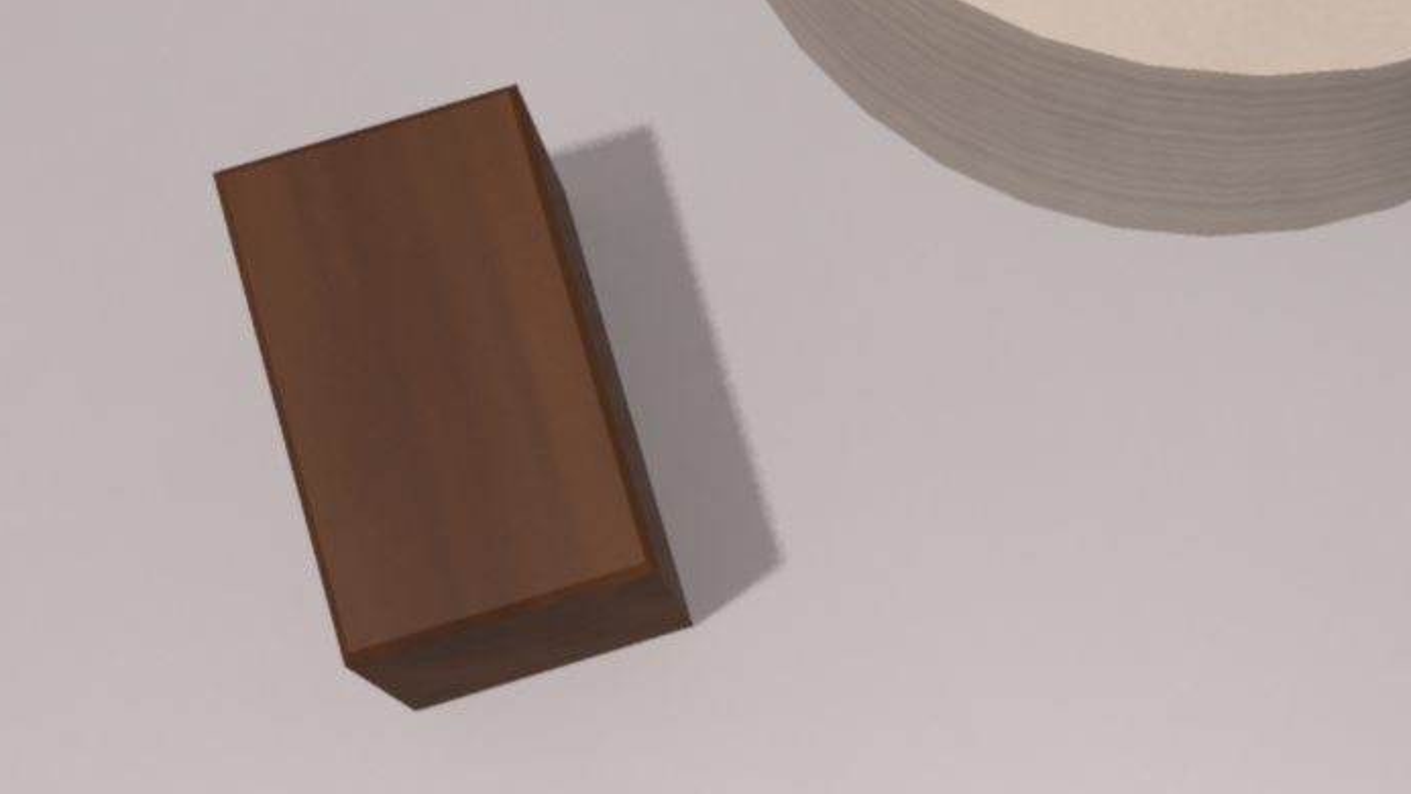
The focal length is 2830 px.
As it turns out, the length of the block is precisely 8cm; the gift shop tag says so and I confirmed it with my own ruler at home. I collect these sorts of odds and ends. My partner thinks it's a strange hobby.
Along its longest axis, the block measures 8cm.
